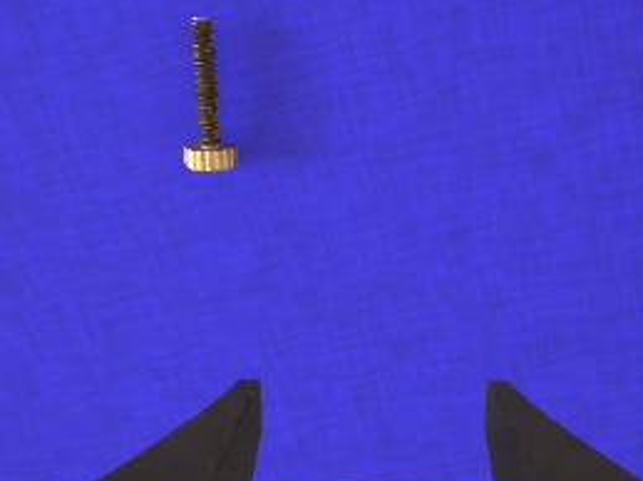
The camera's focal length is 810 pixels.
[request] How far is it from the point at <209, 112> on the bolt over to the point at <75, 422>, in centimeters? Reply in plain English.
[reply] Straight-line distance, the point at <209, 112> on the bolt to the point at <75, 422>: 11.6cm.
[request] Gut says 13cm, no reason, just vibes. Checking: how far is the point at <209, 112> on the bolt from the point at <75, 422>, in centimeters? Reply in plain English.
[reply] Straight-line distance, the point at <209, 112> on the bolt to the point at <75, 422>: 11.6cm.
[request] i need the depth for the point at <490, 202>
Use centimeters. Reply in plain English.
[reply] The depth of the point at <490, 202> is 23.5cm.
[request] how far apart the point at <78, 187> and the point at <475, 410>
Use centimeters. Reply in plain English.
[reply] From the point at <78, 187> to the point at <475, 410> it is 14cm.
